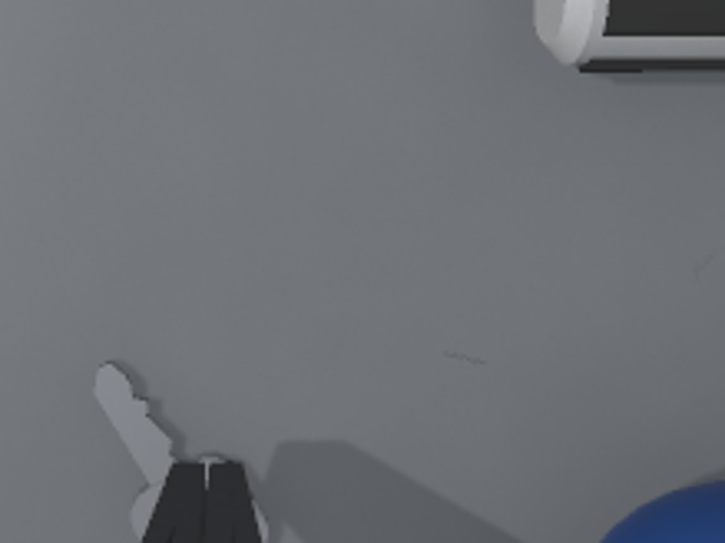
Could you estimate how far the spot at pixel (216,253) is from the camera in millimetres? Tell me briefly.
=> Roughly 154 millimeters.
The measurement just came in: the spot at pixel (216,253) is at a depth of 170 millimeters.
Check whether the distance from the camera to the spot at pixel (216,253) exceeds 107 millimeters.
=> yes
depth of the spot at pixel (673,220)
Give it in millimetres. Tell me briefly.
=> That's 183 millimeters.
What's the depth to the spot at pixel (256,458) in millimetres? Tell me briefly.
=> 177 millimeters.
